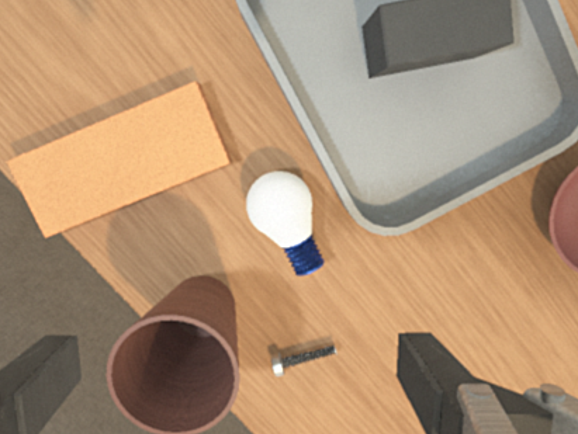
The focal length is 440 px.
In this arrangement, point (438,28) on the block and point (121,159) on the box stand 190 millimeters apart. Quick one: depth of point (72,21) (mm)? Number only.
266
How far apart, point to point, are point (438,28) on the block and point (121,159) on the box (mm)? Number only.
190
